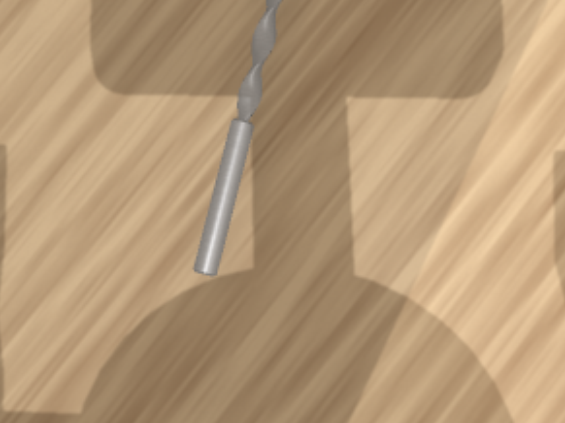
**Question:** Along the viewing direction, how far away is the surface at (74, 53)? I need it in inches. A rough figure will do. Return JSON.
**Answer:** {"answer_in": 7}

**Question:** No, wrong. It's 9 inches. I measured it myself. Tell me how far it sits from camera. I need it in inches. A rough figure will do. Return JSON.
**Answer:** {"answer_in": 9}

